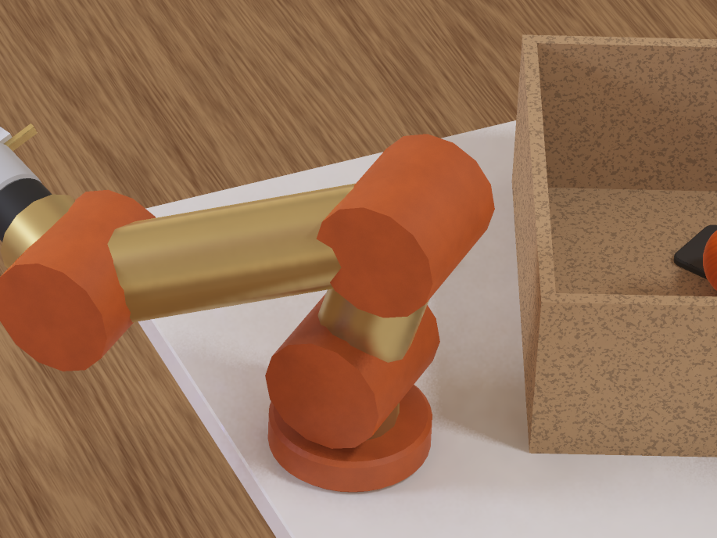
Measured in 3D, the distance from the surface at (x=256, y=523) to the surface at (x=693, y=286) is 0.9 m.
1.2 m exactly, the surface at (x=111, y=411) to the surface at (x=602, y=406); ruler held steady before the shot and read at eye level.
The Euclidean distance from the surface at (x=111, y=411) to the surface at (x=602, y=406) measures 1.2 m.
